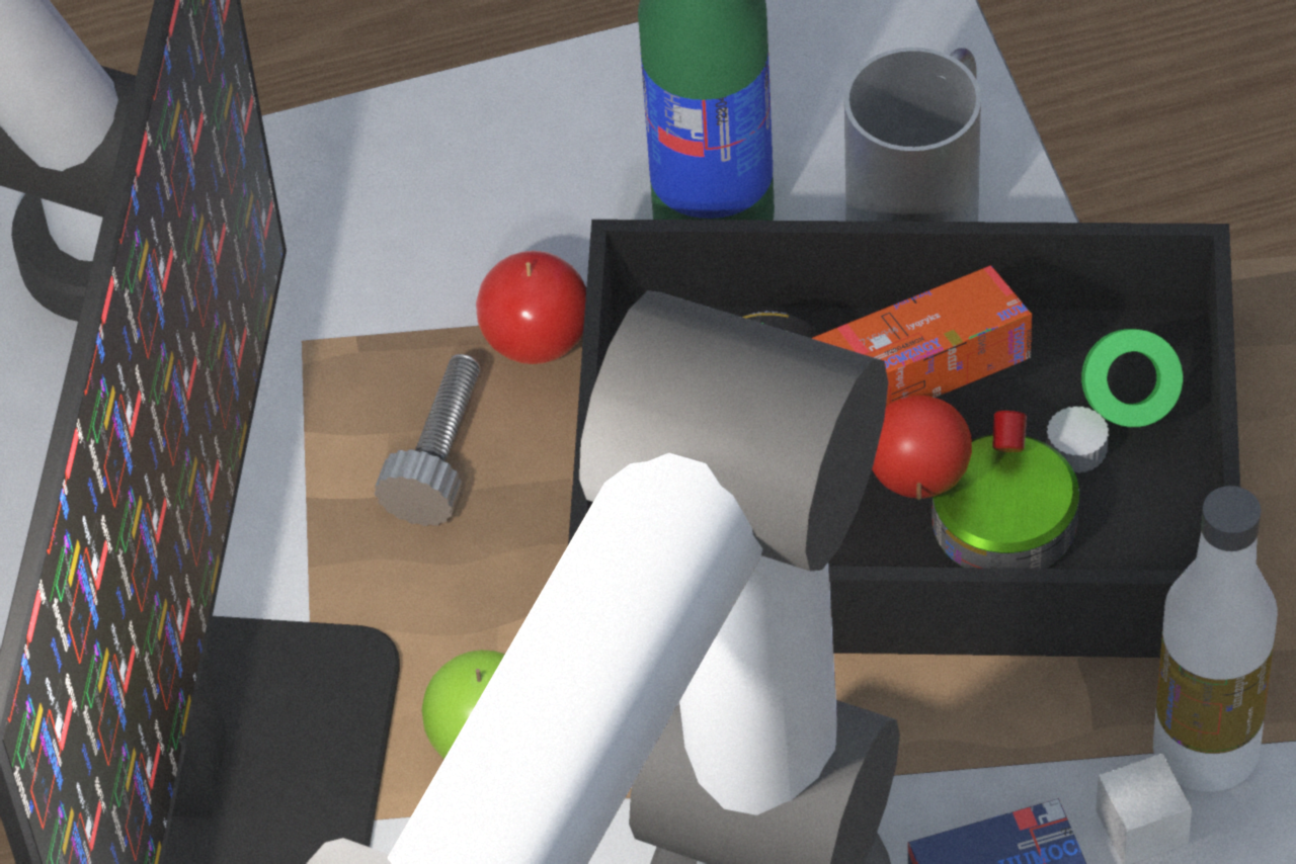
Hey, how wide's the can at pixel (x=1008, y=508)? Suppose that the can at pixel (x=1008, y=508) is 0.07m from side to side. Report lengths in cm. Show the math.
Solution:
Real size ≈ 7.0 cm, as given
There's nothing to calculate: the width is 7.0 cm.
